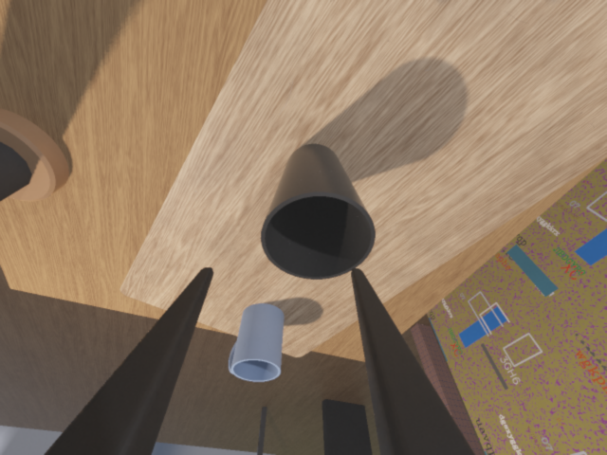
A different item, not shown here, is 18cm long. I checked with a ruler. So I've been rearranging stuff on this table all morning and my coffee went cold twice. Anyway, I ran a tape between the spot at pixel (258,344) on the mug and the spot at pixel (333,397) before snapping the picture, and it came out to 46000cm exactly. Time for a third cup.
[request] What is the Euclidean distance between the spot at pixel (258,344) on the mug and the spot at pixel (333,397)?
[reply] That 46000cm doesn't fit this picture. I'd estimate 259.8cm.
